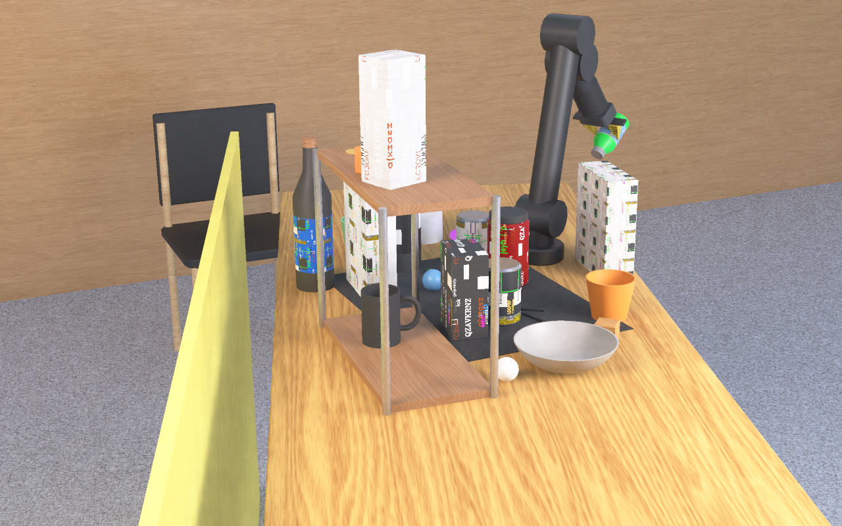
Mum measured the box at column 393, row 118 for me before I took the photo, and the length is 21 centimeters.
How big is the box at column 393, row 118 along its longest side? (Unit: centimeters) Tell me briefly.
The overall length of the box at column 393, row 118 works out to 21 centimeters.
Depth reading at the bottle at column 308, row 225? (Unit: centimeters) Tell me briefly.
The distance from the camera to the bottle at column 308, row 225 is 238 centimeters.
